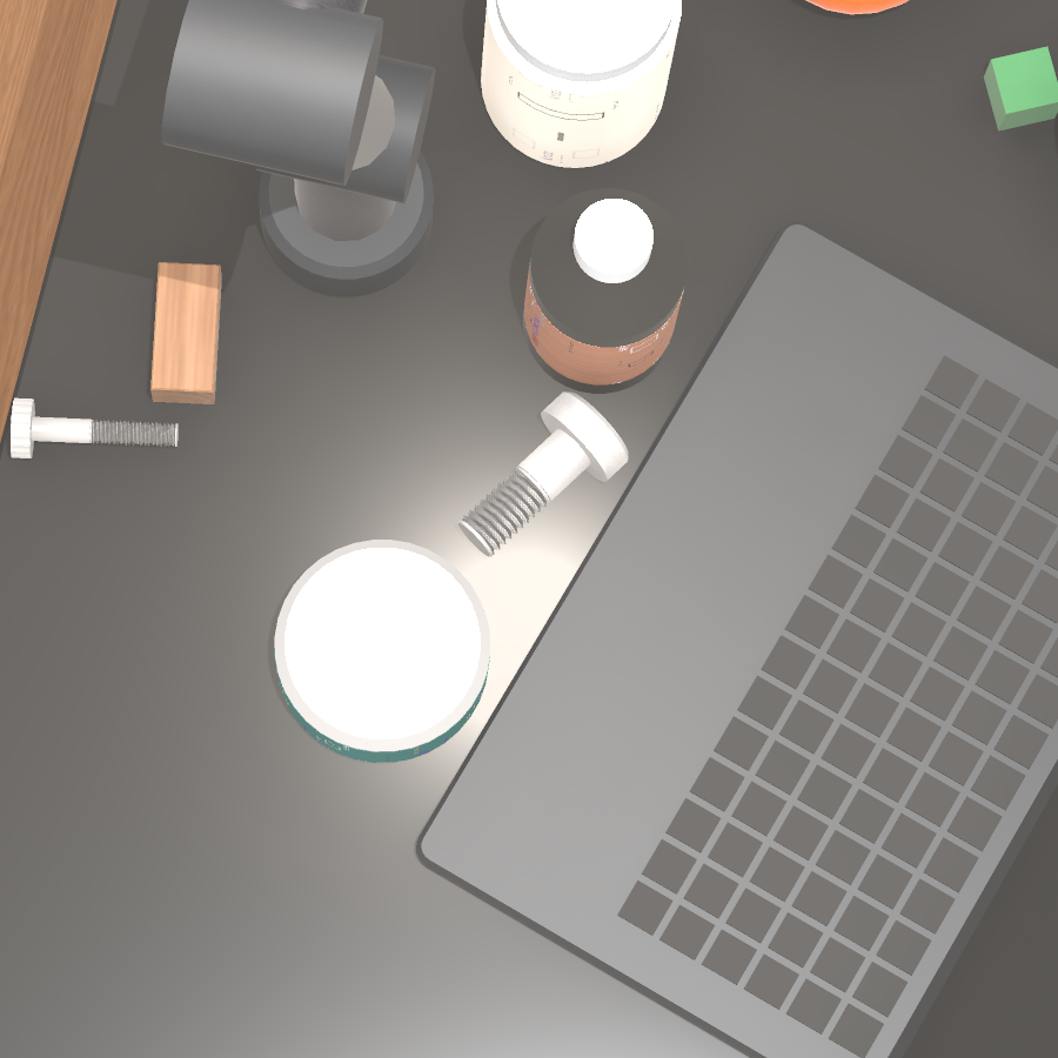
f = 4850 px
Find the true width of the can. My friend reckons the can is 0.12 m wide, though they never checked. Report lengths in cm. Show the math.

Depth ≈ 190.4 cm
Endpoints: (275, 651), (489, 651)
Apparent size = 489 - 275 = 214 px
Actual size = depth * apparent size / focal length = 190.4 * 214 / 4850 = 8.4 cm
